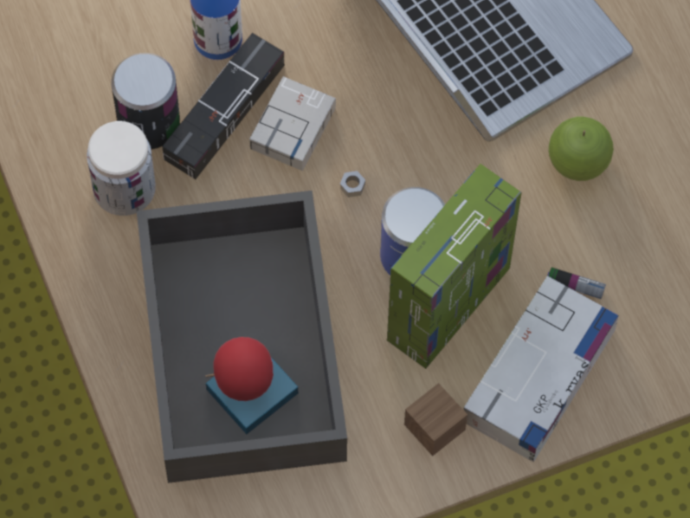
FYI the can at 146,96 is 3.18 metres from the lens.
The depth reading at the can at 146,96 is 3.18 metres.
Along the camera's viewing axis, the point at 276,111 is 3.27 metres out.
